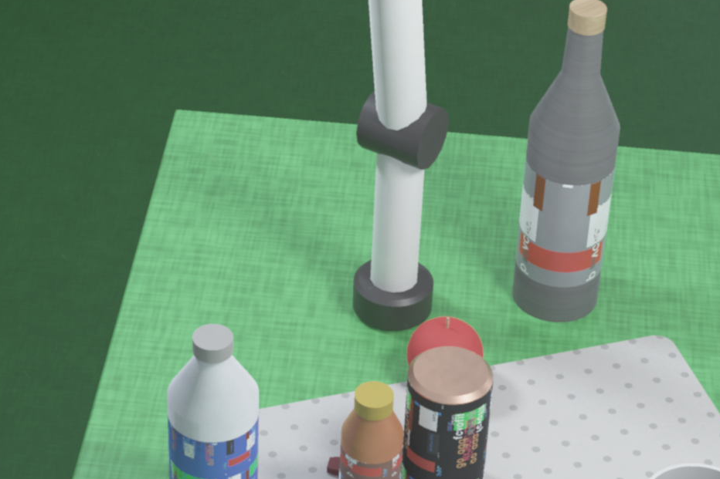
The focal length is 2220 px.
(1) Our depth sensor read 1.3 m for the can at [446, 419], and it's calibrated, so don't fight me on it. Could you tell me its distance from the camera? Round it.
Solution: 1.3 m.
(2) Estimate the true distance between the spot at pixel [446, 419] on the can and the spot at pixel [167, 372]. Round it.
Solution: 0.2 m.
